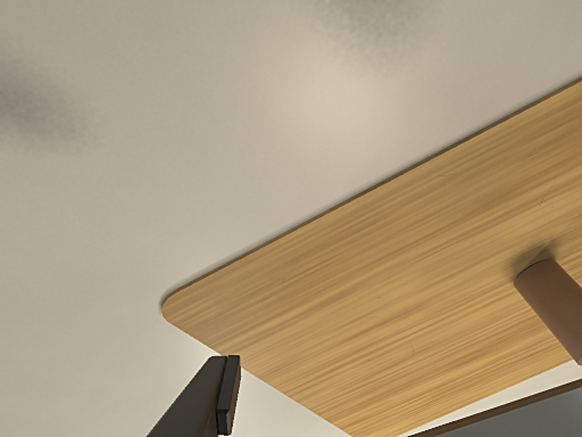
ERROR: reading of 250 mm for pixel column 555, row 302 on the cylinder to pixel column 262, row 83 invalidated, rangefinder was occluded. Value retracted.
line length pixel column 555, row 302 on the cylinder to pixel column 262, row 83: 177 mm.
